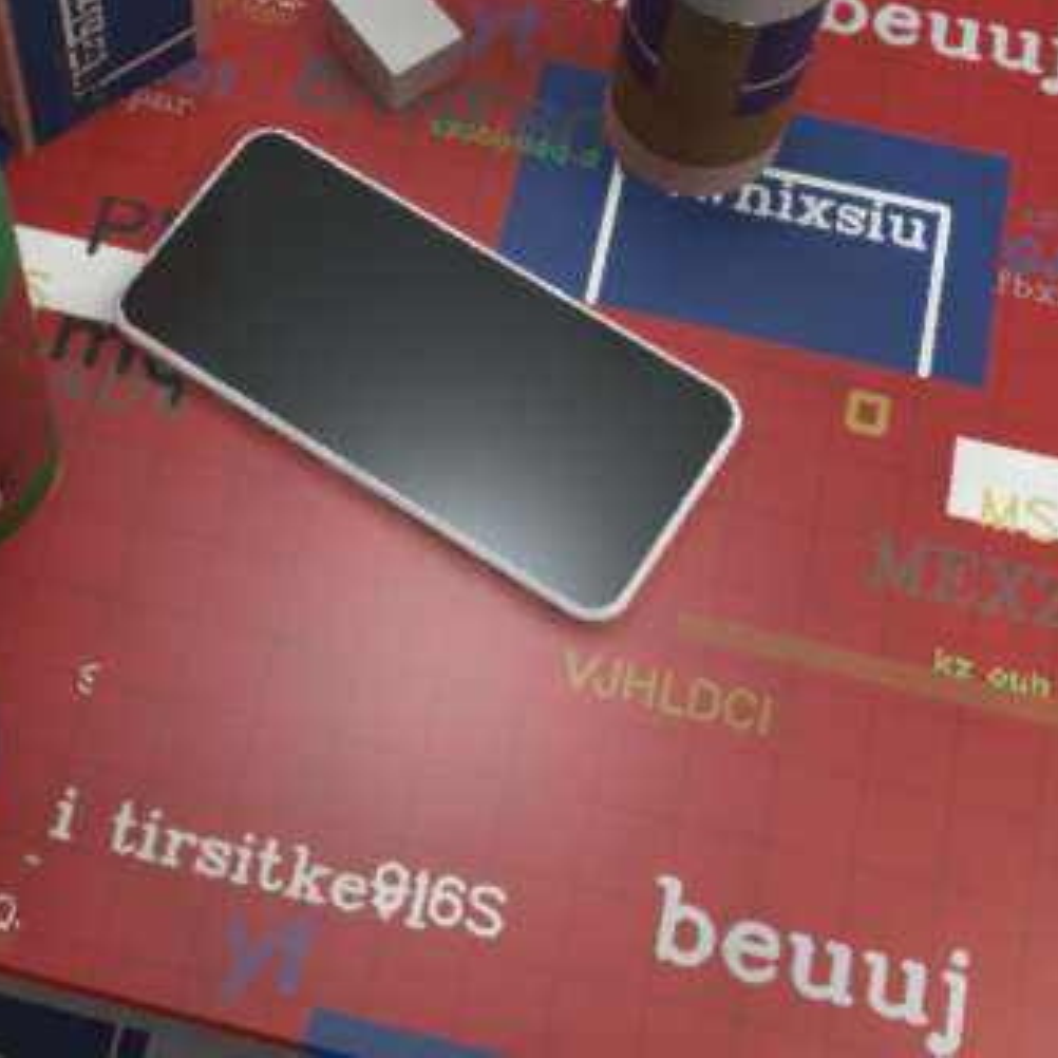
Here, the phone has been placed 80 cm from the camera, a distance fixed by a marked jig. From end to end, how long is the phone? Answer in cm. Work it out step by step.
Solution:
Distance ≈ 80.0 cm (your figure)
Edge pixels: (182, 213), (678, 525)
Apparent size = √((678 − 182)² + (525 − 213)²) = 586 px
Focal length ≈ 2280 px
True size = distance × apparent size / focal length = 80.0 × 586 / 2280 = 20.6 cm
